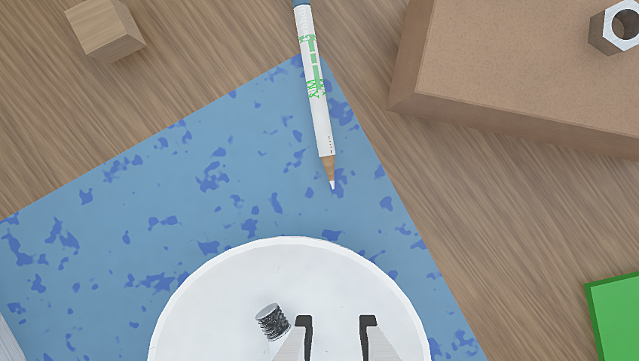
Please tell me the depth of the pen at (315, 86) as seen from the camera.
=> 8.5 inches.
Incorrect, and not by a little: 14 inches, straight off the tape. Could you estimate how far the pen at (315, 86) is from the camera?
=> 14 inches.
